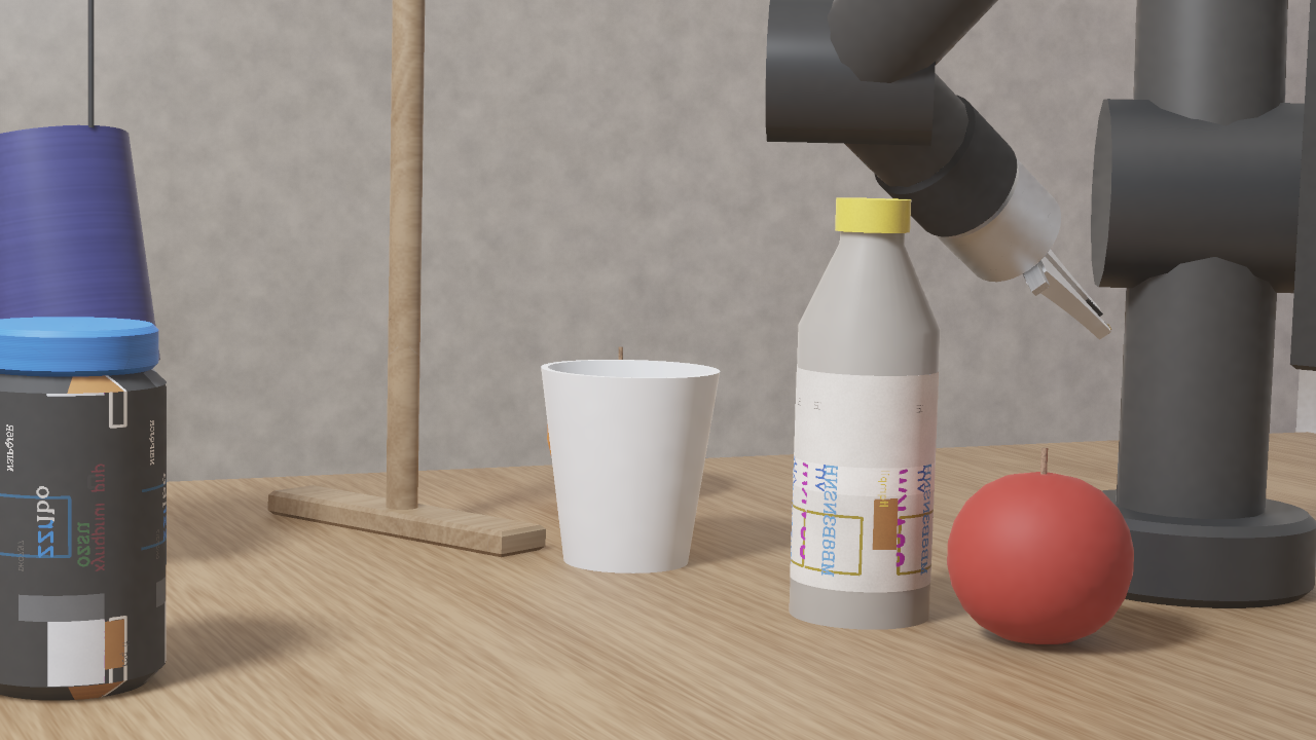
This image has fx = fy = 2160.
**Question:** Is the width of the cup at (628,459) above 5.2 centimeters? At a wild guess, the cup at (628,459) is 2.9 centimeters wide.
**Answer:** Yes.

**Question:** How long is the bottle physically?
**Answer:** 17 centimeters.

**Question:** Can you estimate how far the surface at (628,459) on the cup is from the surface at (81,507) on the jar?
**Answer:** 29.5 centimeters.

